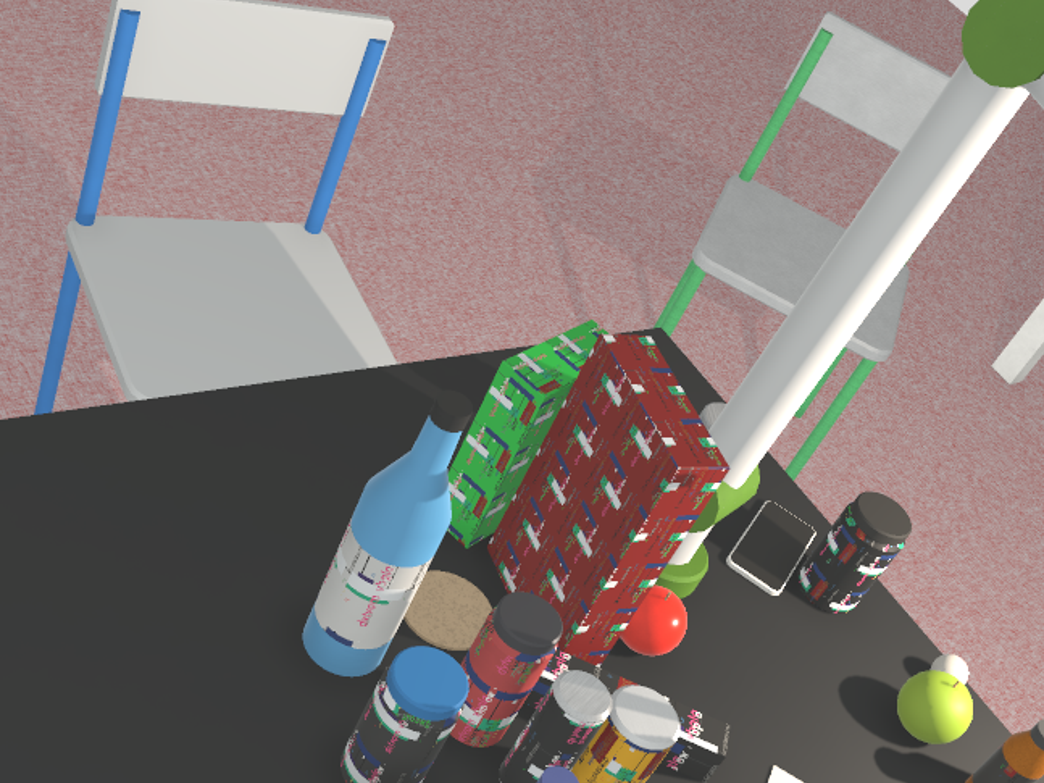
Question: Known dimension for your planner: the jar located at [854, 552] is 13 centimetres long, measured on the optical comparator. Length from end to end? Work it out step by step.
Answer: True size ≈ 13.0 cm (given)
There's nothing to calculate: the length is 13.0 cm.
